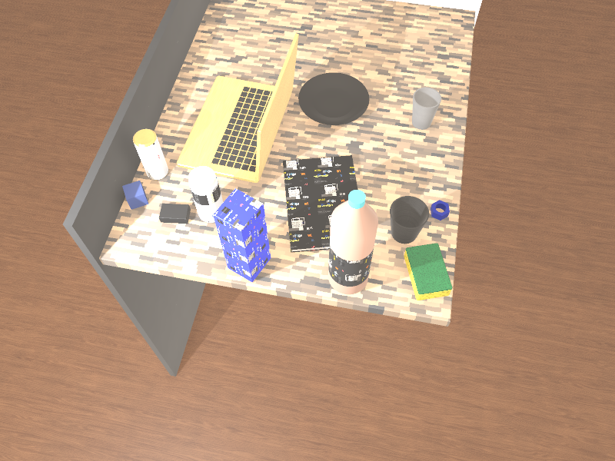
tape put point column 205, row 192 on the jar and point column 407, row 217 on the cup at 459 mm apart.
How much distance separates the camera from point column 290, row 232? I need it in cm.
132.9
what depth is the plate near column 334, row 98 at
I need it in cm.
154.8
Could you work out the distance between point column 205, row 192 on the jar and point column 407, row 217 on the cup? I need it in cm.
45.9
